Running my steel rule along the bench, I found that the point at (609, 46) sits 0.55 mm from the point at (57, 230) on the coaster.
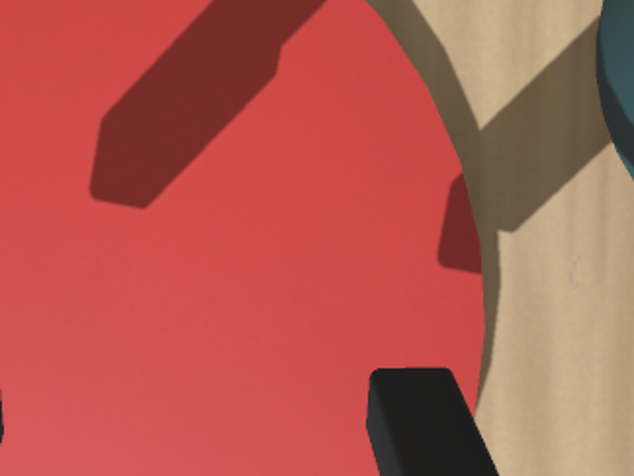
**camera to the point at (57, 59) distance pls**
Looks like 108 mm.

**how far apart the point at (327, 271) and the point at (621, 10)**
It comes to 40 mm.

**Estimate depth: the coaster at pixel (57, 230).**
Maybe 110 mm.

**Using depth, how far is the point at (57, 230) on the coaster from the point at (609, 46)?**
Roughly 63 mm. The 0.55 mm figure must have the wrong number or unit.

